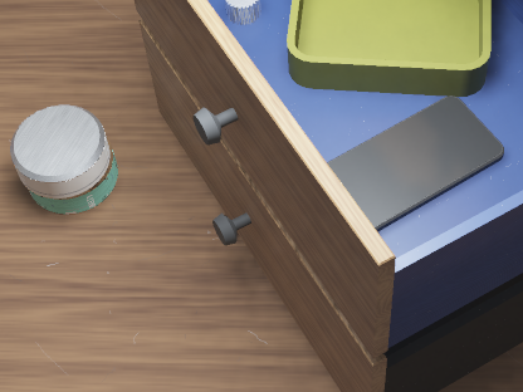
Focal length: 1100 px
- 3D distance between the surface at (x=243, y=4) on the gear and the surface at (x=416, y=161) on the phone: 20.5 cm
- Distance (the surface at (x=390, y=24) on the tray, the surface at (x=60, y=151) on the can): 31 cm
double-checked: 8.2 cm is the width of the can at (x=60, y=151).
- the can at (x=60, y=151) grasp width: 8.2 cm
